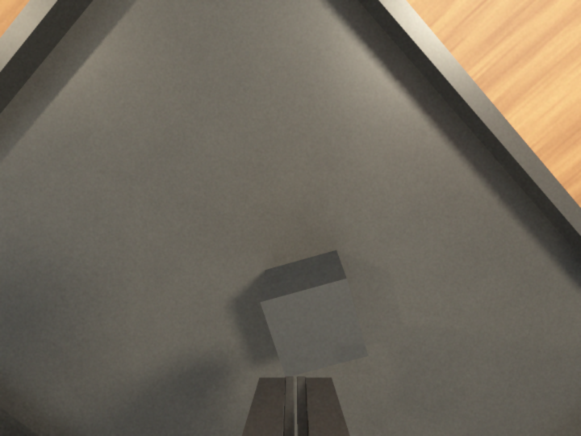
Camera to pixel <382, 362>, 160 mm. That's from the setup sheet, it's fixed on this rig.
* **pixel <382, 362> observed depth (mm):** 160
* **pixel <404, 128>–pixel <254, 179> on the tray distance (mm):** 53
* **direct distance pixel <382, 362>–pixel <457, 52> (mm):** 113
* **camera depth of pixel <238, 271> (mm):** 151
